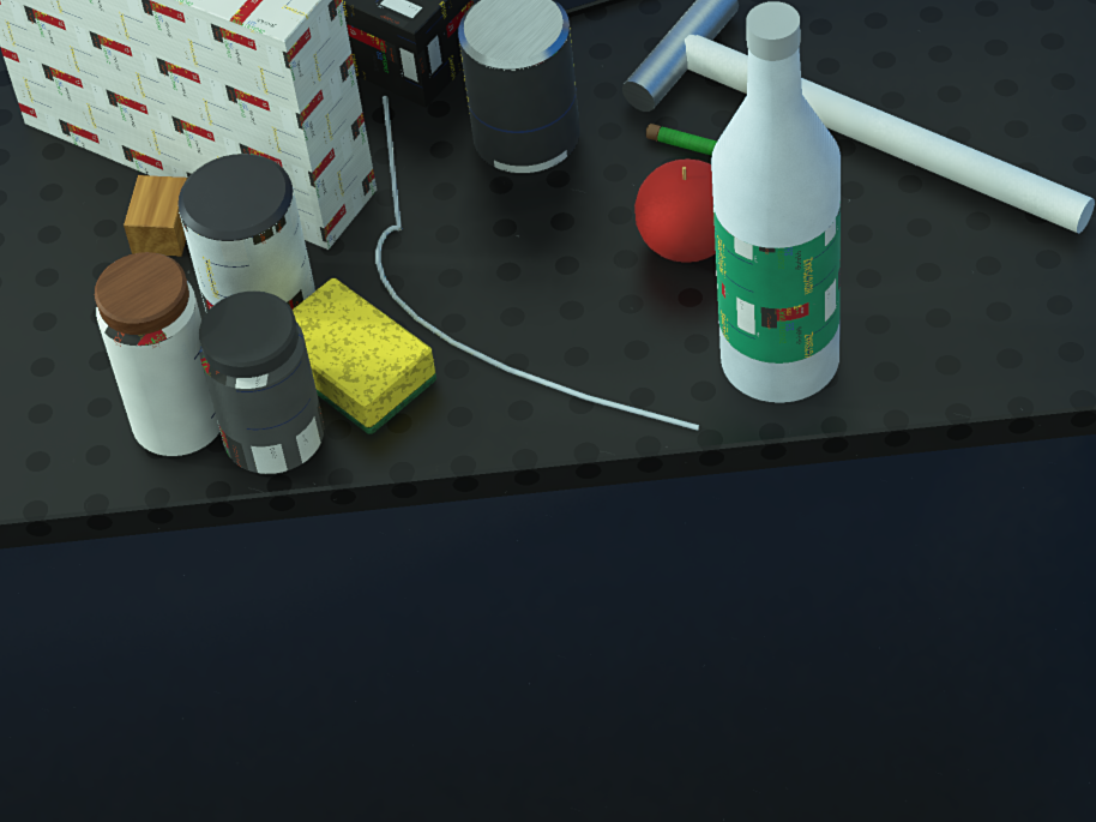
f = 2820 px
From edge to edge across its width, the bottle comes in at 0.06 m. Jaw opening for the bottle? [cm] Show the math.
True size = 6.0 cm (from the question)
Answer: 6.0 cm
